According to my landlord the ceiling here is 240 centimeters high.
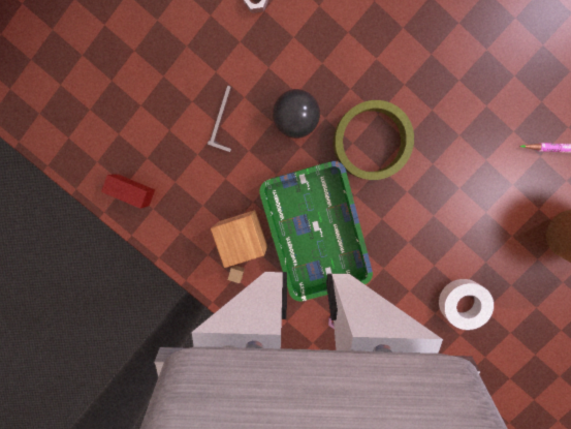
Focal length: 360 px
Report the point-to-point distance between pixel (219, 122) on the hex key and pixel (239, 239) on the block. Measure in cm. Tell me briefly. 14.9 centimeters
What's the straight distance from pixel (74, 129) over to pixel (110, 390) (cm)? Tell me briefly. Approximately 47.9 centimeters.
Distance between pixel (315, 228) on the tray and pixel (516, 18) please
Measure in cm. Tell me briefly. It comes to 35 centimeters.
